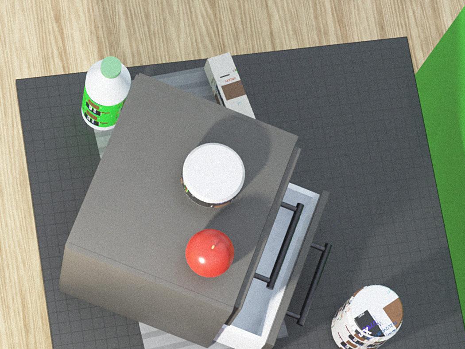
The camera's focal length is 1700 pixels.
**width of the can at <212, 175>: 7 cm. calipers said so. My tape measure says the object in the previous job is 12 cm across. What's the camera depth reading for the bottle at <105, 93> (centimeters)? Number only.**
206

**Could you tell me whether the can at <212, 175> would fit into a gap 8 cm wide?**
Yes.

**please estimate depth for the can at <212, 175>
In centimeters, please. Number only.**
192

